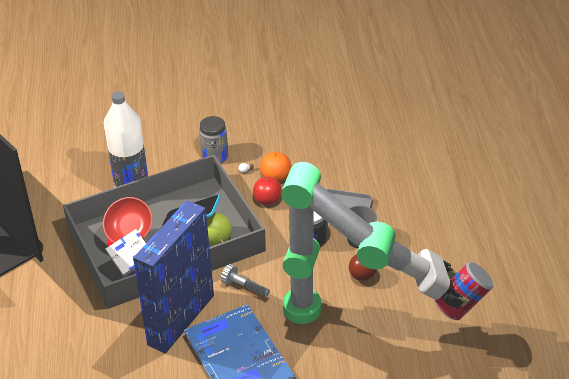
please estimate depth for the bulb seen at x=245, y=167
9 feet.
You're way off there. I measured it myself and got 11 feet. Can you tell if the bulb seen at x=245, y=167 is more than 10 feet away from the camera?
Yes.
